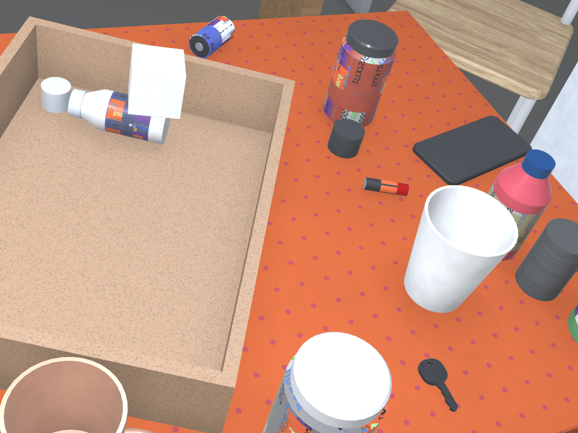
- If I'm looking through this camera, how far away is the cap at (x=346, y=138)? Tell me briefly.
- The distance between the lens and the cap at (x=346, y=138) is 85.1 centimetres.
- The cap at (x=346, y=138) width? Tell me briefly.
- The cap at (x=346, y=138) measures 3.6 centimetres across.
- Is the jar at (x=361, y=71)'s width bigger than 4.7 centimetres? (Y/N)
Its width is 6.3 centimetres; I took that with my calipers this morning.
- Y.
